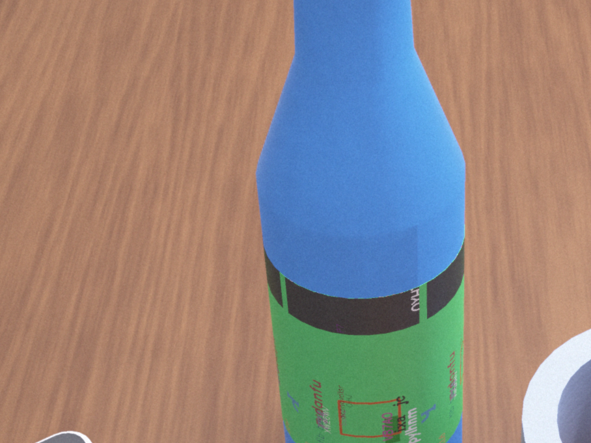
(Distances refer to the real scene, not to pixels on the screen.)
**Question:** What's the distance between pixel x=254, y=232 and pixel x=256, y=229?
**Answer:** 0.002 m

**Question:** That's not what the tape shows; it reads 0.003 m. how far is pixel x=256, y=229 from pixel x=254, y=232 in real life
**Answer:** 0.003 m

